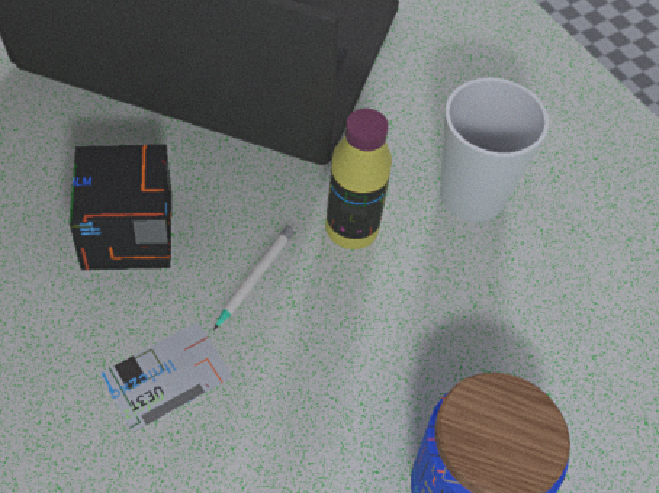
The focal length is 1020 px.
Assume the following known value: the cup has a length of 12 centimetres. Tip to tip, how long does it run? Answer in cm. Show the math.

Actual span = 12.0 cm (your figure)
No estimate is needed, so the answer is 12.0 cm.
